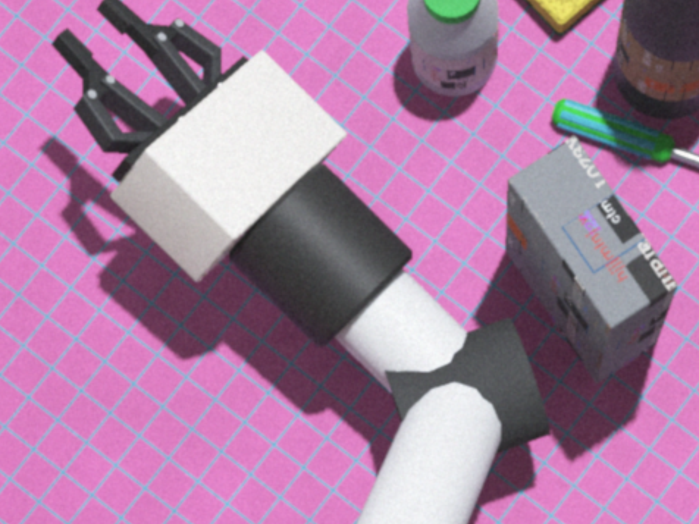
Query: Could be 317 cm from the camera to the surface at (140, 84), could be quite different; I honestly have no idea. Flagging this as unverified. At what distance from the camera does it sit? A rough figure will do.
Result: 150 cm, roughly.
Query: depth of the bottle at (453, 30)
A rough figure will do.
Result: It's roughly 139 cm from the lens.
